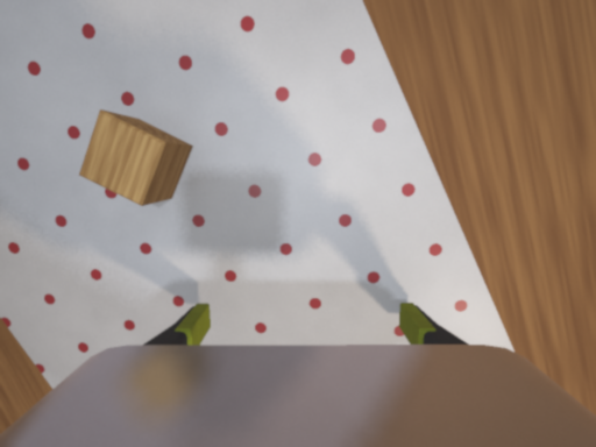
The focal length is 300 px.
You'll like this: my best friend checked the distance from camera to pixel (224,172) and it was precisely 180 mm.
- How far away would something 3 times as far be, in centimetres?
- 54 centimetres.
